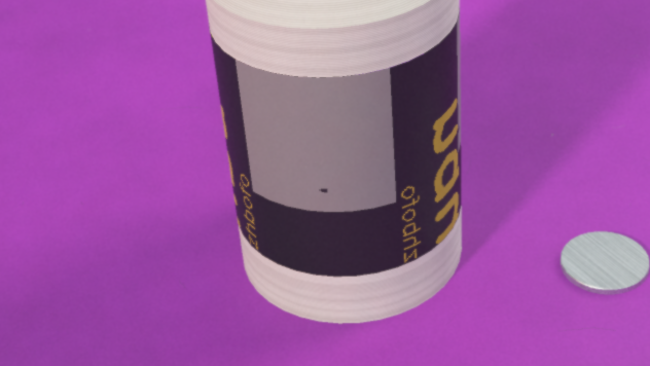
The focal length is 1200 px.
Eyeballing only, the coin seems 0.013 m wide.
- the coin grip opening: 0.022 m
